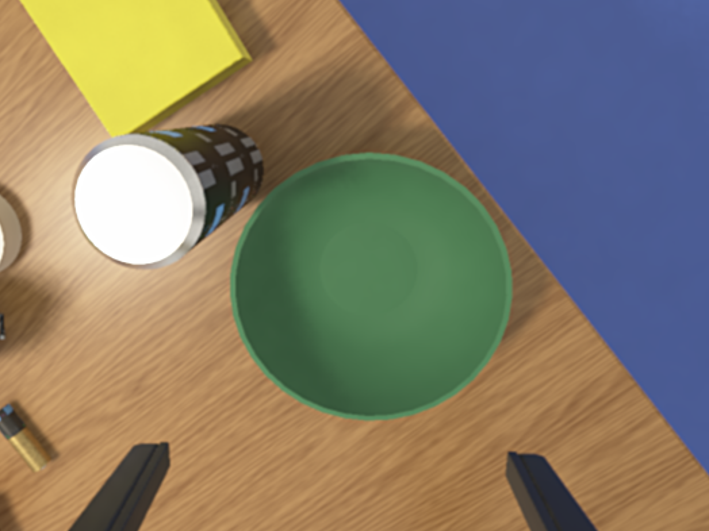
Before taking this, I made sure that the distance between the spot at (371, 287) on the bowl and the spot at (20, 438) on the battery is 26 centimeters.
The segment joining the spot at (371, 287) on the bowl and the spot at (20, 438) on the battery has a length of 26 centimeters.
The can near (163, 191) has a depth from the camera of 21 centimeters.
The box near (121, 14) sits 29 centimeters from the camera.
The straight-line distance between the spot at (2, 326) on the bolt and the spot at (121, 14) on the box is 22 centimeters.
